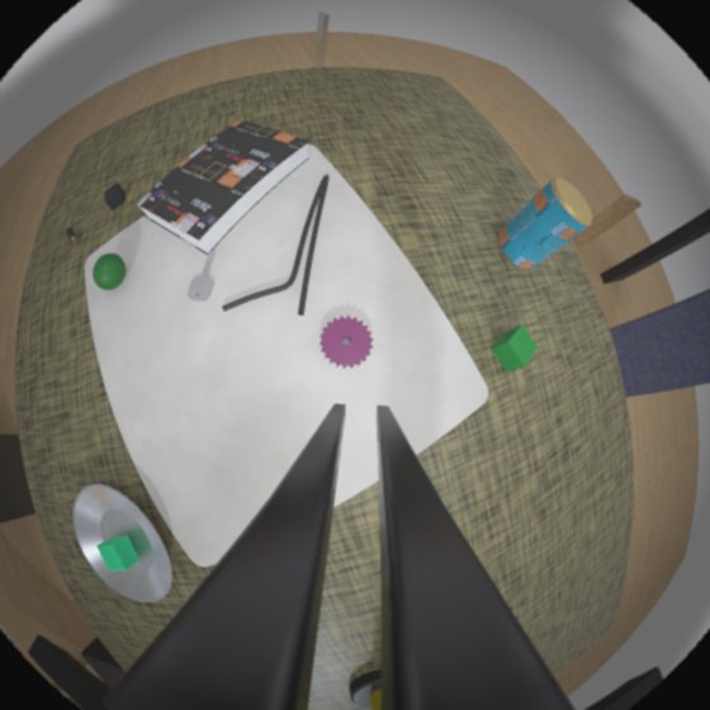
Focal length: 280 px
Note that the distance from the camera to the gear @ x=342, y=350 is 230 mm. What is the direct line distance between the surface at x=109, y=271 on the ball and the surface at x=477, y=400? 382 mm
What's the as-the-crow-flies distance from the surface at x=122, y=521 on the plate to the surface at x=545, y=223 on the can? 518 mm
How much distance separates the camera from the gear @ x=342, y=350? 230 mm
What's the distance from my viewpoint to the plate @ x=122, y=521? 170 mm
